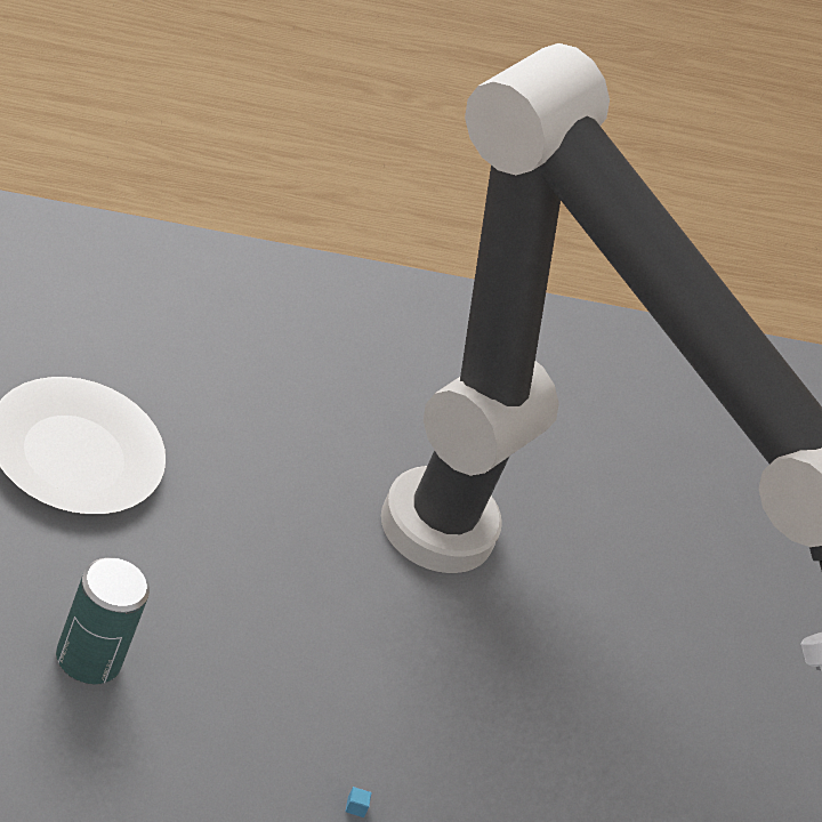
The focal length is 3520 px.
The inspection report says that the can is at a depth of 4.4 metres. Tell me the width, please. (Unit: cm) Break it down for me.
Depth: about 440.0 cm (given)
Endpoints: (70, 609), (134, 633)
Apparent size = sqrt((134 - 70)^2 + (633 - 609)^2) = 68 px
Physical size = depth * apparent size / focal length = 440.0 * 68 / 3520 = 8.5 cm
